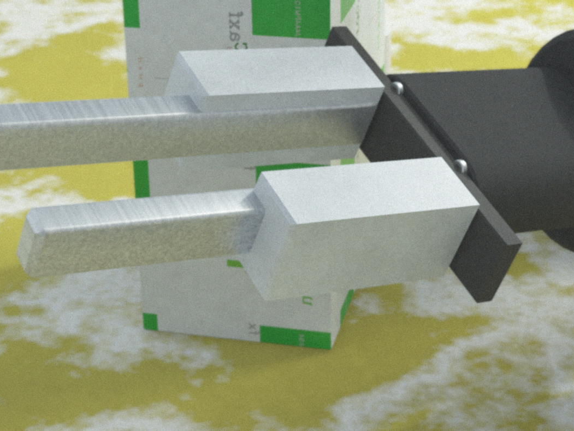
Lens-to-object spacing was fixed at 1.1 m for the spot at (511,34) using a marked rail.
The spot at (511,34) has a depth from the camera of 1.1 m.
